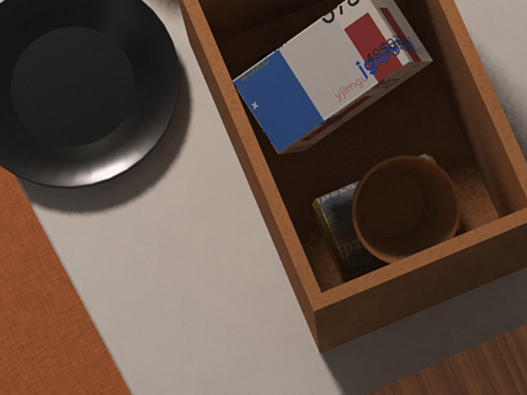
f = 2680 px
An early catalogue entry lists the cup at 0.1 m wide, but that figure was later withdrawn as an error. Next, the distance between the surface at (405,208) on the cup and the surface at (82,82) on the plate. around 0.32 m
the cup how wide around 0.09 m
